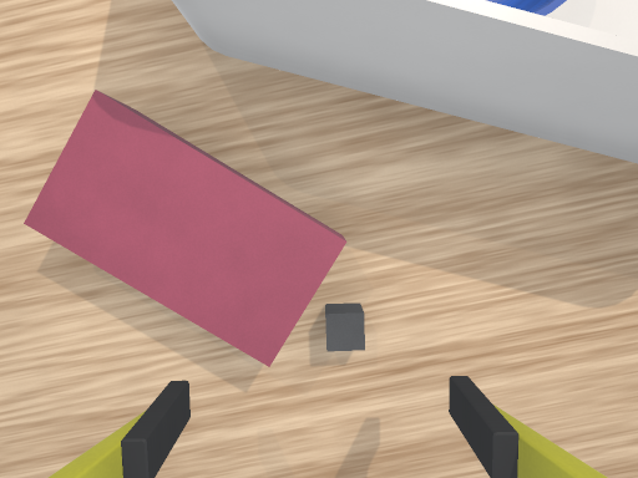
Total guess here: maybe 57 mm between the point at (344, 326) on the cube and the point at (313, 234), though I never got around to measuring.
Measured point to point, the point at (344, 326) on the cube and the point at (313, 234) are 48 mm apart.
